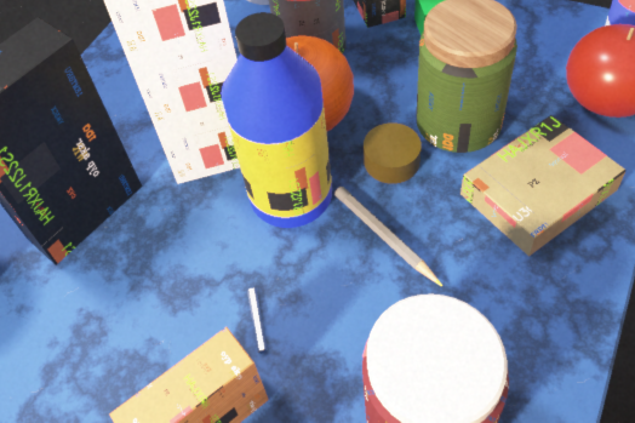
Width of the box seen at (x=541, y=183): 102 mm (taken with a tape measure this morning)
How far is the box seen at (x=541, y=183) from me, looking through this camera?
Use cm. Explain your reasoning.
Real size = 10.2 cm (your figure)
Edges: (489, 220), (590, 144)
Apparent size = √((590 − 489)² + (220 − 144)²) = 126 px
Focal length ≈ 700 px
Distance = focal length × real size ÷ apparent size = 700 × 10.2 ÷ 126 = 56.7 cm
